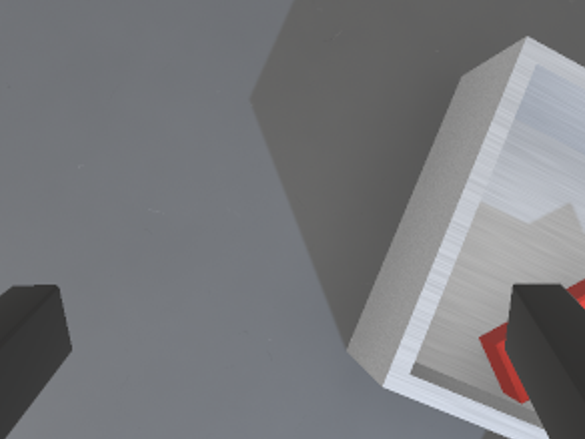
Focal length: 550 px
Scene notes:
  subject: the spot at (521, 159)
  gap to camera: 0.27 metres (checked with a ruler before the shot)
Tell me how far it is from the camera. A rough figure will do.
0.27 metres
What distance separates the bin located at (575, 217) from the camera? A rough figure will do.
0.27 metres
